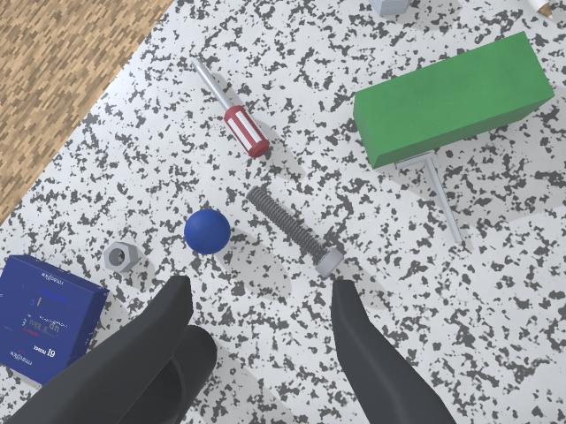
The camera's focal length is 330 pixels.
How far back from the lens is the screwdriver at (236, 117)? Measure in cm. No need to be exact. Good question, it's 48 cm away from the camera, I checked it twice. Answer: 48
